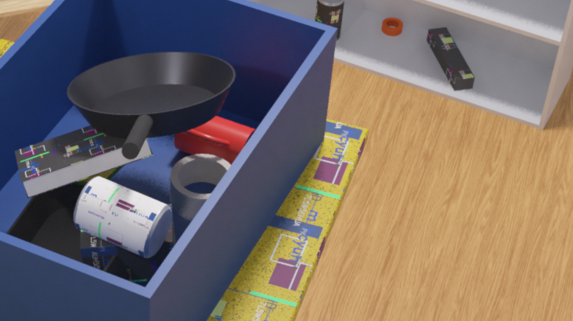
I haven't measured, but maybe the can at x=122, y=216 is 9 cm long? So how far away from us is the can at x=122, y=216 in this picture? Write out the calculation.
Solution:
Physical size ≈ 12.3 cm
Edges: (78, 198), (166, 235)
Apparent size = √((166 - 78)² + (235 - 198)²) = 95 px
Focal length ≈ 1480 px
Depth = focal length × physical size / apparent size = 1480 × 12.3 / 95 = 191.6 cm
